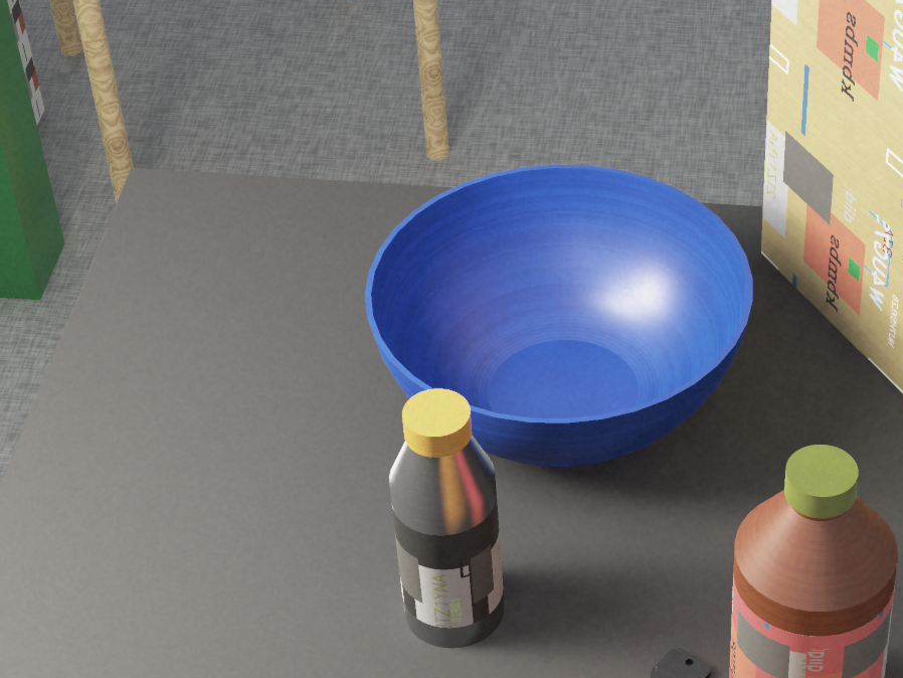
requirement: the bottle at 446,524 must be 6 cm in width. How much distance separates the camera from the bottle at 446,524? 102 cm
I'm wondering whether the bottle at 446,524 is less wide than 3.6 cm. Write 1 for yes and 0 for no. 0
